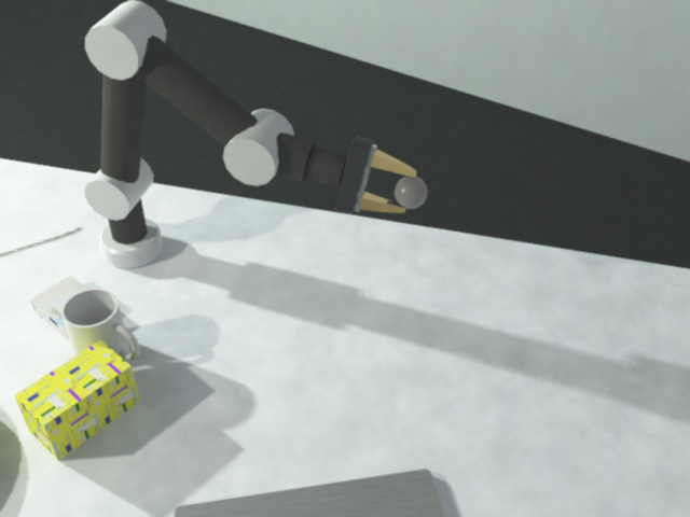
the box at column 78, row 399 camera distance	0.895 m
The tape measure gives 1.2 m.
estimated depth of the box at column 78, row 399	1.2 m
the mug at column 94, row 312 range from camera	1.388 m
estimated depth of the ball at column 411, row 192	1.29 m
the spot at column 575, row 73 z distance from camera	3.883 m
